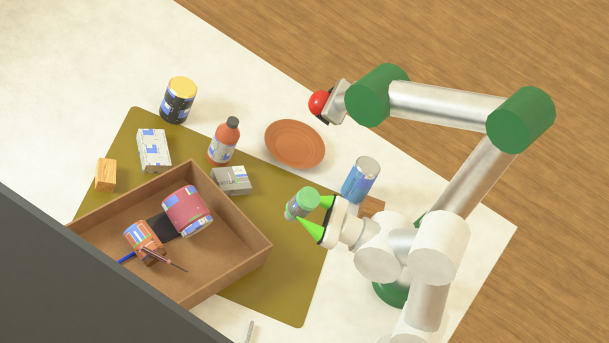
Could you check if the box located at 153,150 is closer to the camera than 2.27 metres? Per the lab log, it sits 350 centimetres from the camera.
no
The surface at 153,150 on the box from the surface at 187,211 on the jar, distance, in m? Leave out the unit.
0.25
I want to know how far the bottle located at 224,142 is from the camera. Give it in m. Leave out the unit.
3.51
